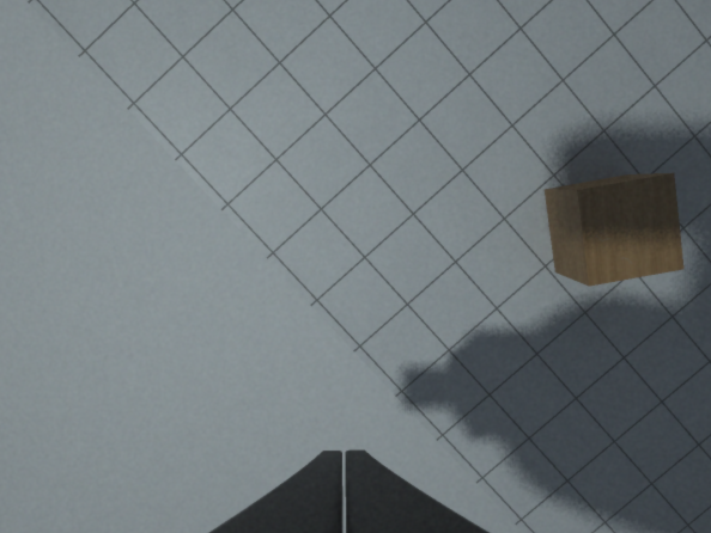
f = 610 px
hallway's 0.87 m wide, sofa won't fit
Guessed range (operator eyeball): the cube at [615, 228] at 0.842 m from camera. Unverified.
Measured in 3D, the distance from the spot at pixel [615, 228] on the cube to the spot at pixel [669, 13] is 0.097 m.
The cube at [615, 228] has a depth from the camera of 0.219 m.
